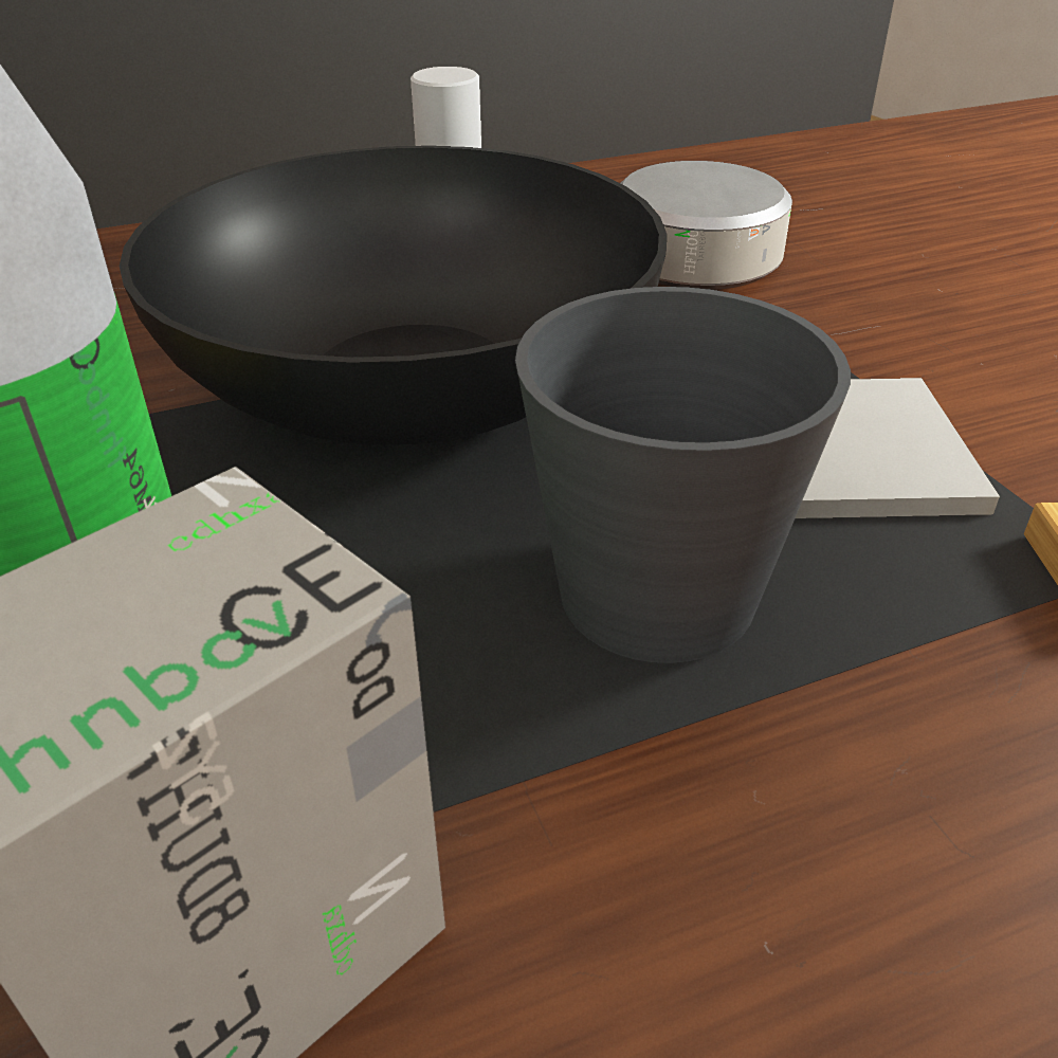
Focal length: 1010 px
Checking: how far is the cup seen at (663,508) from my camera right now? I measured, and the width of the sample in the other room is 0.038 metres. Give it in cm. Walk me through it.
Actual size ≈ 7.5 cm
Opposite edges: (525, 408), (793, 520)
Size in the image = √((793 − 525)² + (520 − 408)²) = 290 px
Depth = focal length × actual size ÷ size in the image = 1010 × 7.5 ÷ 290 = 26.1 cm
